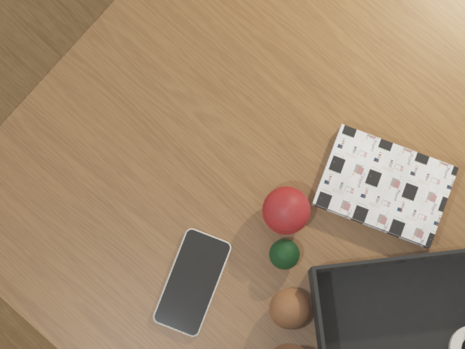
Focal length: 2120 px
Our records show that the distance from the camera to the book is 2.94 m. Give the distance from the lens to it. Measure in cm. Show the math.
Depth = 294.0 cm (your figure)
Answer: 294.0 cm
